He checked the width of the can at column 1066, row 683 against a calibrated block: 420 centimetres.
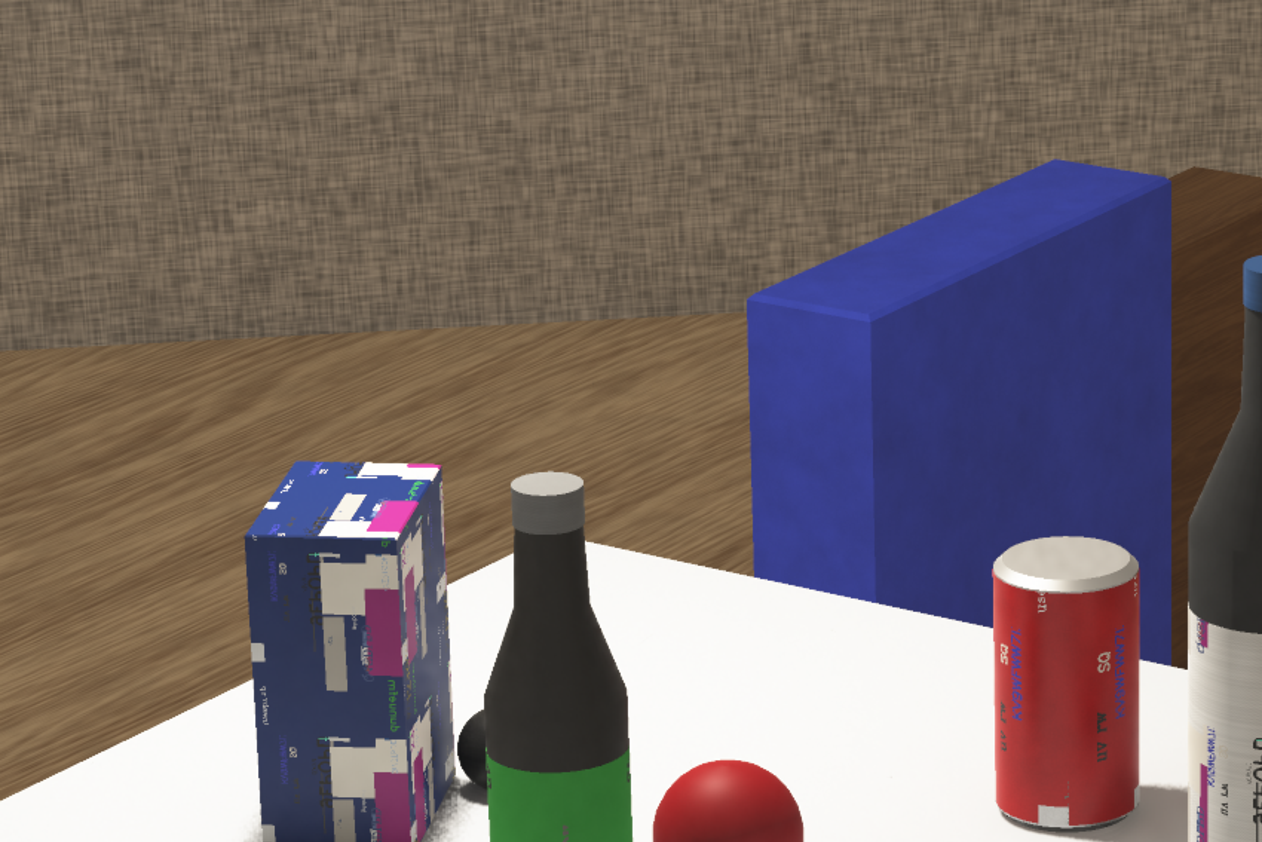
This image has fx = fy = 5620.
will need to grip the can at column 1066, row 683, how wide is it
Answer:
About 7 centimetres, going by the photo. Is 420 centimetres a typo?
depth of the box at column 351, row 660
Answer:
Around 250 centimetres
